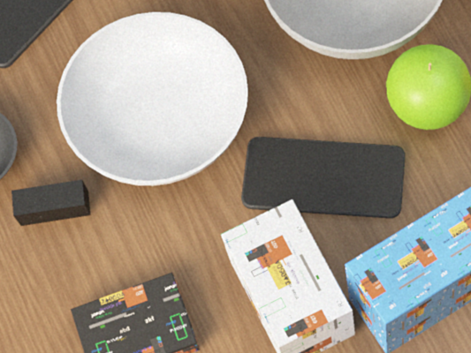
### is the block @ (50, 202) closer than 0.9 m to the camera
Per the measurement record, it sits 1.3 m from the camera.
No.

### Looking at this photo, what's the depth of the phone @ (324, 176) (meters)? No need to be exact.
1.3

